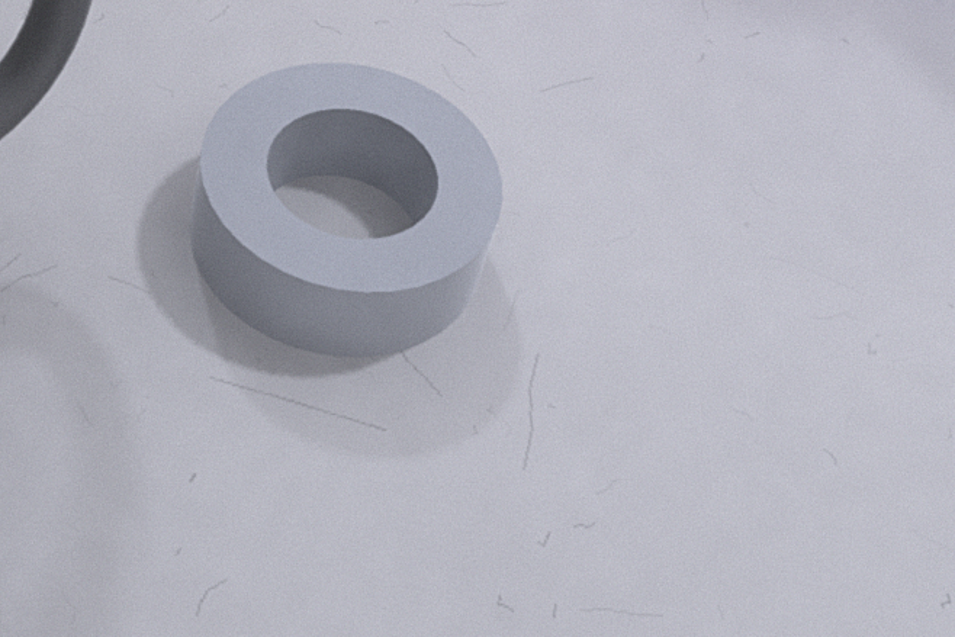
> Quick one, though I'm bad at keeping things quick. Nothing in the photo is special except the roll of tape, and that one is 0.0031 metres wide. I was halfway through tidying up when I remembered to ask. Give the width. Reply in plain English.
0.0031 metres can't be right. It looks like about 0.054 metres.
